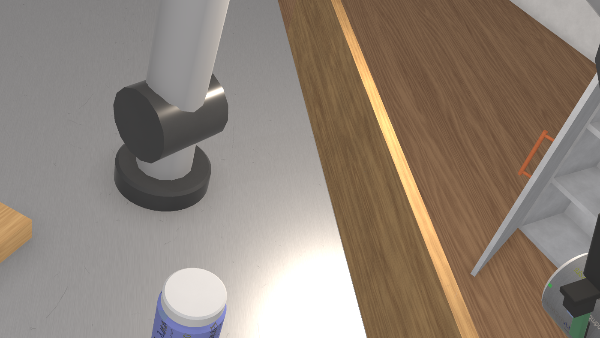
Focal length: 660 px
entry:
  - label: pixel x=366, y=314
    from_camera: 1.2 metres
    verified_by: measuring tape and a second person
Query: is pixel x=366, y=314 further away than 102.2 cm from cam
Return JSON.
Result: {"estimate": true}
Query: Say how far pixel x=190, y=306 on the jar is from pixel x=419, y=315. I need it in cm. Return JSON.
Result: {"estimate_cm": 39}
